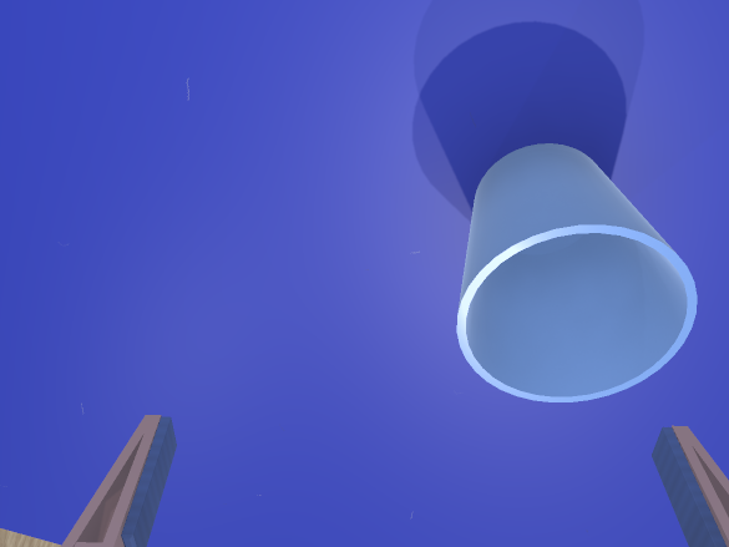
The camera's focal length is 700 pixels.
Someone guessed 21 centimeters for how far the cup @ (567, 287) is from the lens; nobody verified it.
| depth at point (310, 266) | 31.5 centimeters. |
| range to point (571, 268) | 28.9 centimeters. |
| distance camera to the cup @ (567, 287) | 28.4 centimeters. |
